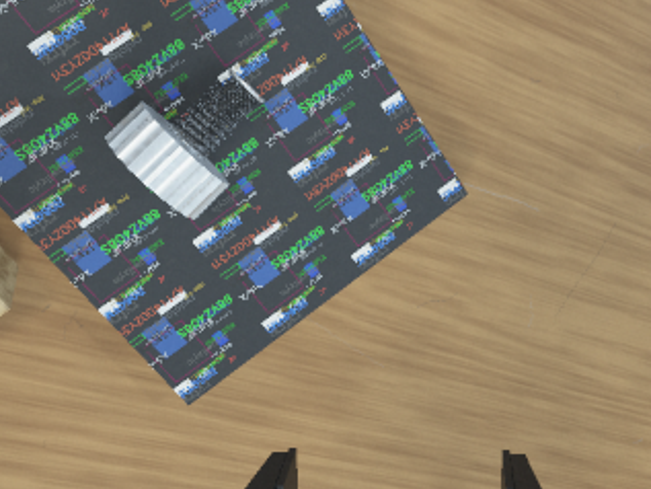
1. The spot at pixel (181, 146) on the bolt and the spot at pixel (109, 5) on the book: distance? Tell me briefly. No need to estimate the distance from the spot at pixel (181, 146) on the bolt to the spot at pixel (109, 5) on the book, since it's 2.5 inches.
From what you told me, 2.5 inches.
